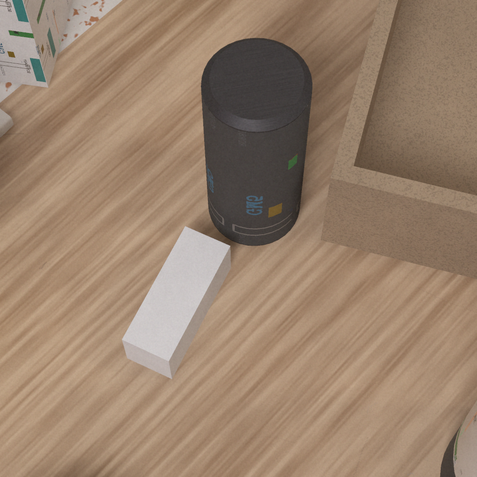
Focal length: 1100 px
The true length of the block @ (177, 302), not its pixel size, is 7.8 cm.
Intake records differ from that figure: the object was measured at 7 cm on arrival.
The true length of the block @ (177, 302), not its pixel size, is 7 cm.
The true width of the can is 4.6 cm.
